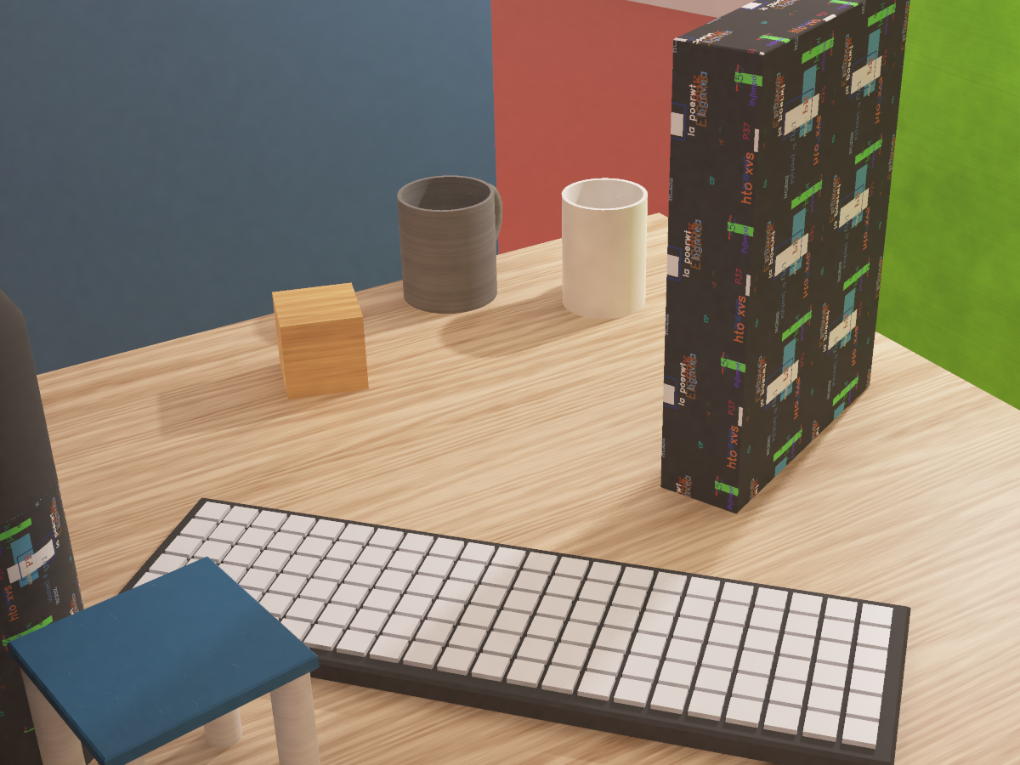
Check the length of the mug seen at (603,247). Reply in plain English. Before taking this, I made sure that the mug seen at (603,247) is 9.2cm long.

9.2cm.

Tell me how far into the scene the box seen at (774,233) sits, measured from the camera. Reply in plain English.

The depth is 70.2cm.

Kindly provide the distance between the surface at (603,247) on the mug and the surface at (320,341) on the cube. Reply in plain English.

Straight line: 19.2cm.

